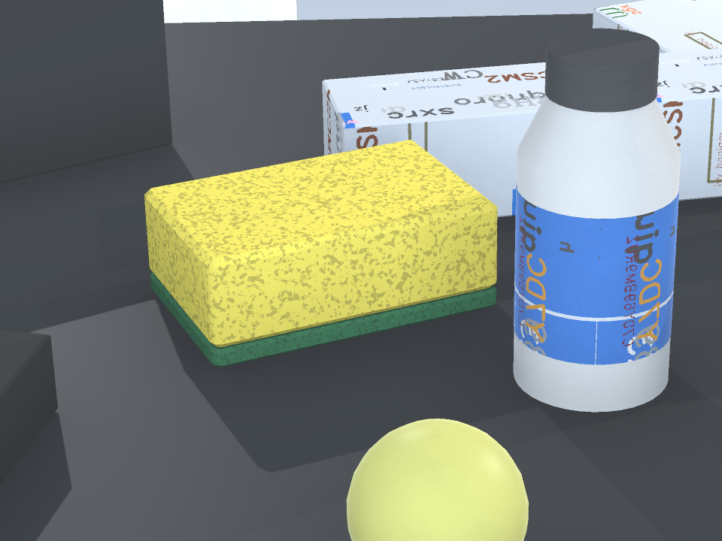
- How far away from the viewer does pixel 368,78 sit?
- 67.1cm.
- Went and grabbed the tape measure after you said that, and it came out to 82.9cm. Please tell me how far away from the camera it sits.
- 82.9cm.
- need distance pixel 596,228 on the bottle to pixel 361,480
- 13.5cm.
